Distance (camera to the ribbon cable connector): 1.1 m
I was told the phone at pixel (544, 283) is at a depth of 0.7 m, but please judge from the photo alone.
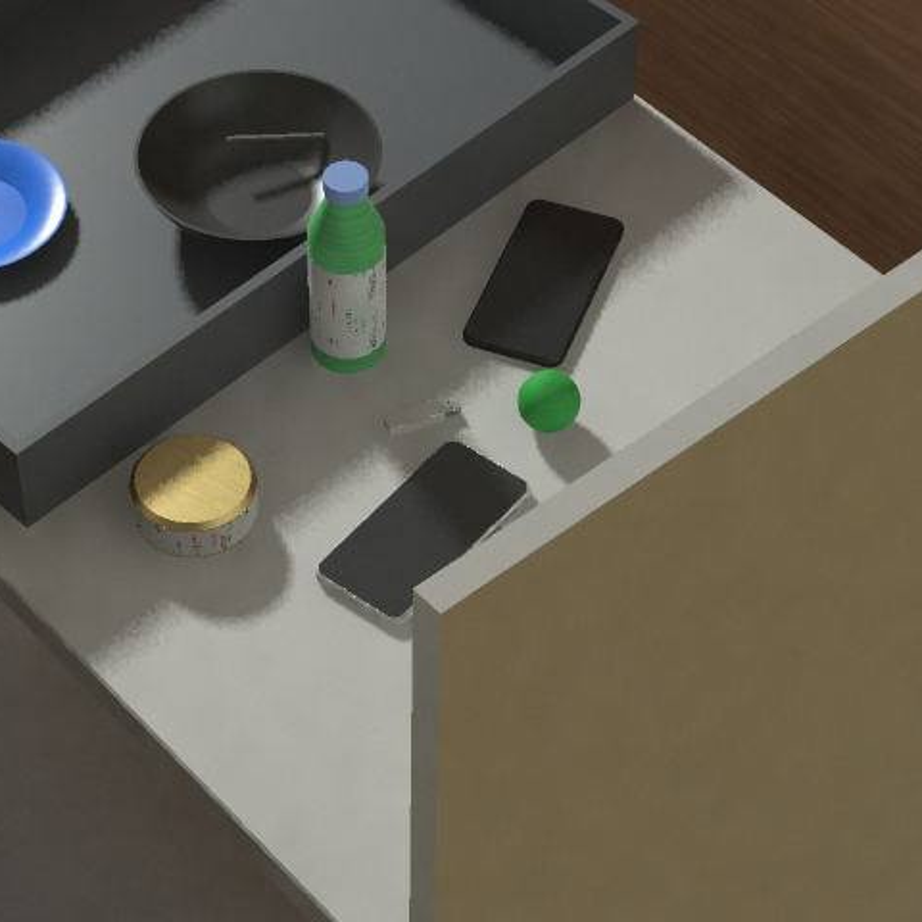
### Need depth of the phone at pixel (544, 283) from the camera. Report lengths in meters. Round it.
Maybe 2.1 m.

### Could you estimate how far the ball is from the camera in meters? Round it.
Estimated at 2 m.

